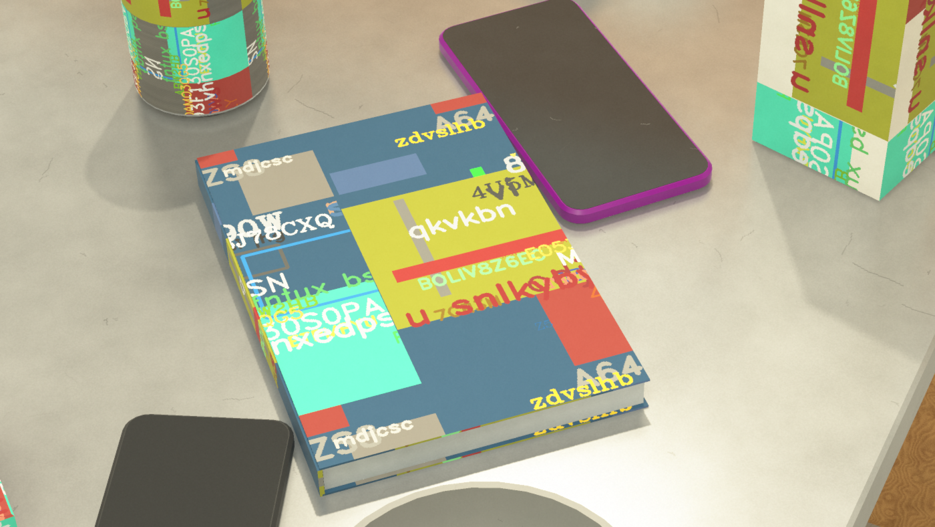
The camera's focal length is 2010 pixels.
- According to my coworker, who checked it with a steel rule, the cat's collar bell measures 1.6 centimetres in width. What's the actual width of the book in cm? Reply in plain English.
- Maybe 14.1 centimetres.
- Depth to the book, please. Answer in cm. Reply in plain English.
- 84.8 centimetres.
